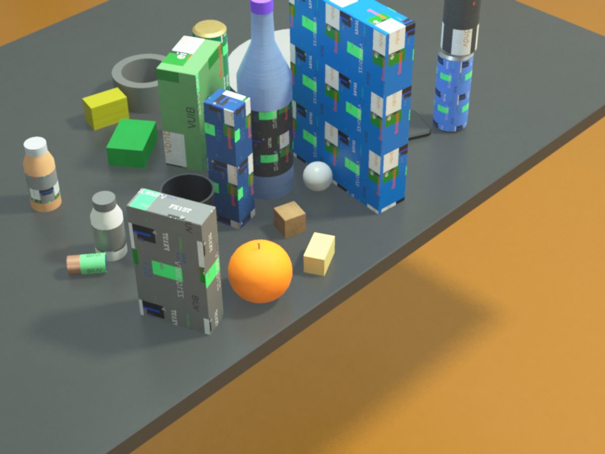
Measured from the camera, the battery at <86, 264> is 148 cm away.
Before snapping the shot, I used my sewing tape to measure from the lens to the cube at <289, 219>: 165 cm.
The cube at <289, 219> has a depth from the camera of 165 cm.
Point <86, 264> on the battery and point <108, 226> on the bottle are 6 cm apart.
